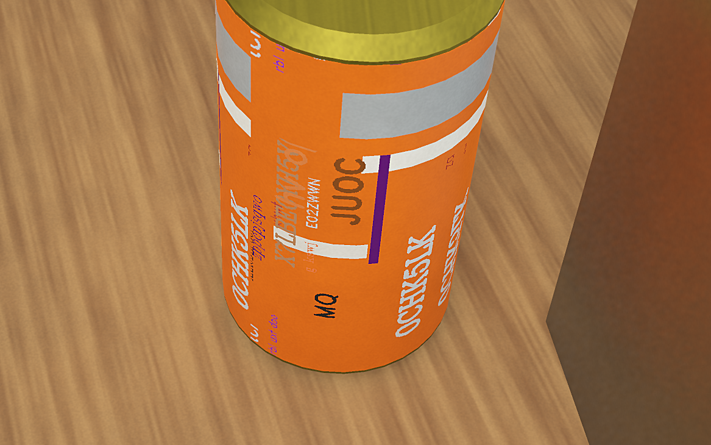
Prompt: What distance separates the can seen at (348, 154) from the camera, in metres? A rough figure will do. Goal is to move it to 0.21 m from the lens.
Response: 0.29 m, roughly.

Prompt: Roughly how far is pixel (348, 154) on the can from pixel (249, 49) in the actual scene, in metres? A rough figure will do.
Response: About 0.03 m apart.

